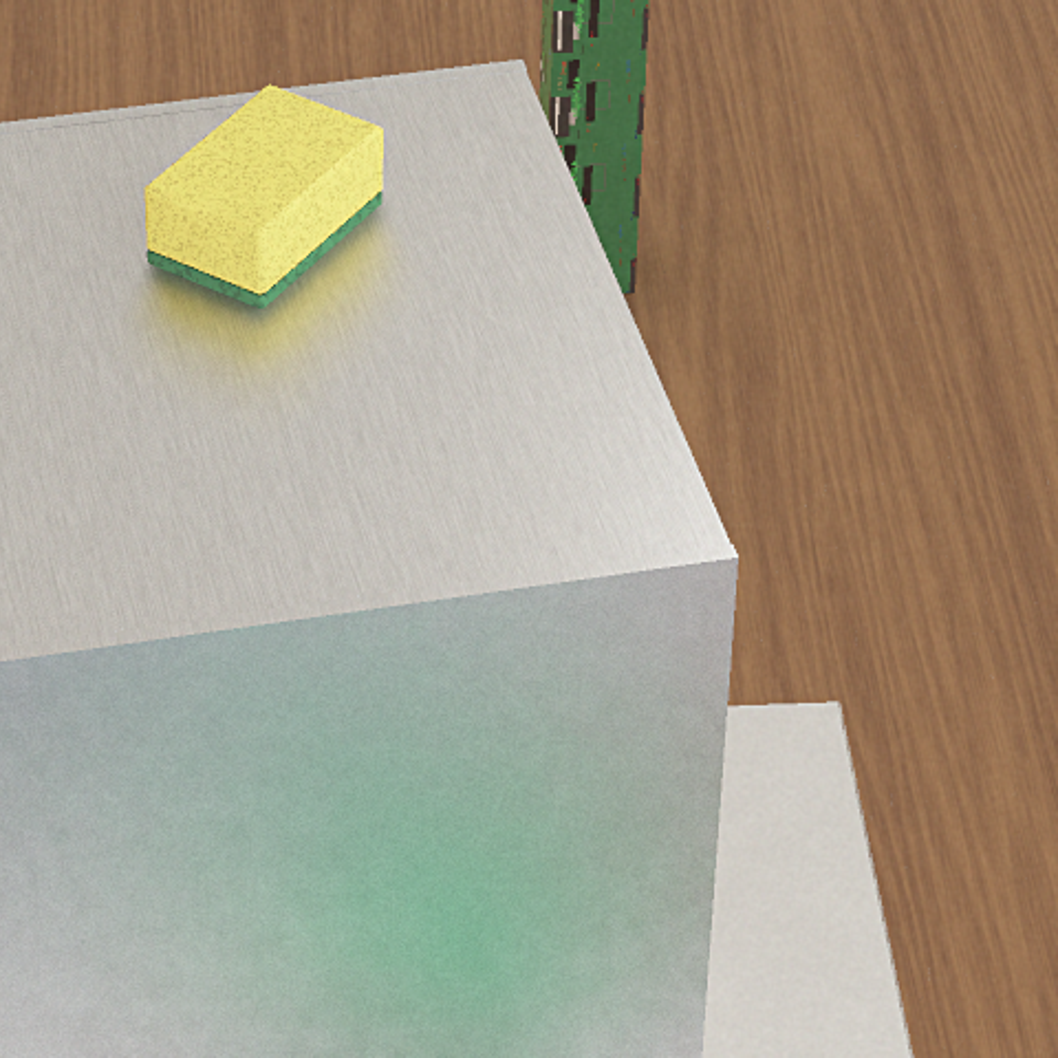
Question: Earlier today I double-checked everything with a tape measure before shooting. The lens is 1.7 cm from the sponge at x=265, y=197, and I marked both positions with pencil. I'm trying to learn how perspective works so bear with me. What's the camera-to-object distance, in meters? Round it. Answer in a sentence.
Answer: I think there's been a mix-up: it looks like 1.7 m, not 1.7 cm.

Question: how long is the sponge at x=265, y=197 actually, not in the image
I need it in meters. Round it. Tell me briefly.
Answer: 0.1 m or so.

